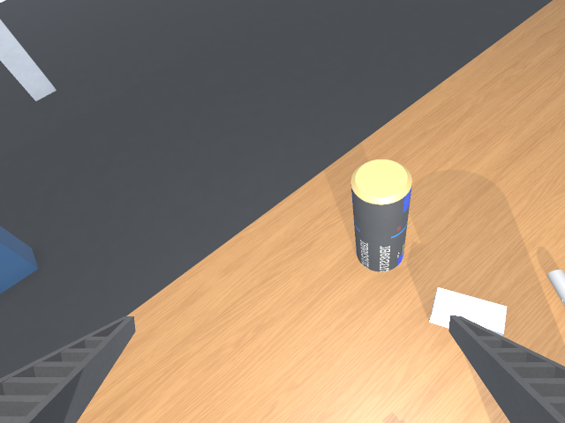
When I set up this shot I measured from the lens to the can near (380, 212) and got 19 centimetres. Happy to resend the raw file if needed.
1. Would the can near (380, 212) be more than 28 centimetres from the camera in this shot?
No.
